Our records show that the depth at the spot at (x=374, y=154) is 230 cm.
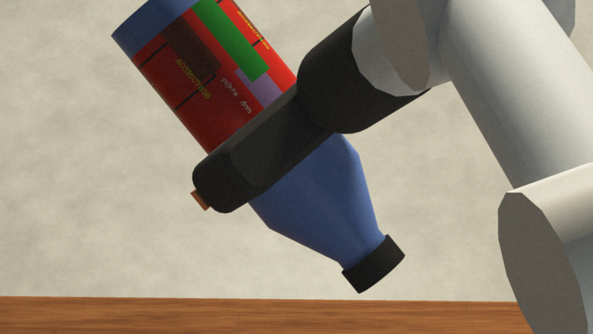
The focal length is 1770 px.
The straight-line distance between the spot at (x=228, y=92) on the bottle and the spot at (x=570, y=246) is 38.5 cm.
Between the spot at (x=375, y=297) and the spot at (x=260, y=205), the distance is 131.9 cm.
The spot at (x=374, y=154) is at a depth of 230 cm.
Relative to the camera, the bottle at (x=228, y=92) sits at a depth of 84.2 cm.
